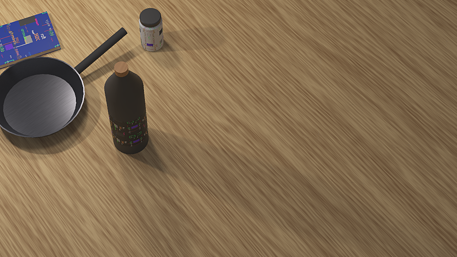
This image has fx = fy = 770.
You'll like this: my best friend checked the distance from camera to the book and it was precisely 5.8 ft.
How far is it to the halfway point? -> That would be 2.9 ft.
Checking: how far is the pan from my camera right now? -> It's 5.6 ft away.
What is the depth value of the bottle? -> It's 4.8 ft away.
